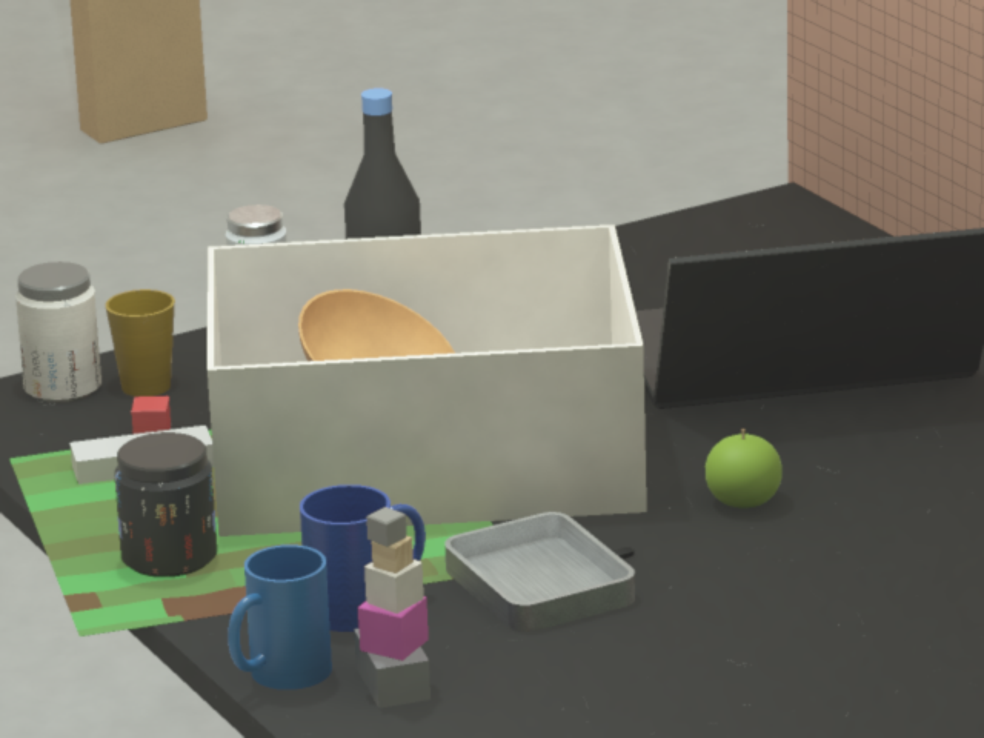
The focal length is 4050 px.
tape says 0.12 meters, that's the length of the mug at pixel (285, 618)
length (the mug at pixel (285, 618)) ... 0.12 meters.
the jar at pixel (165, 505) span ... 0.13 meters.
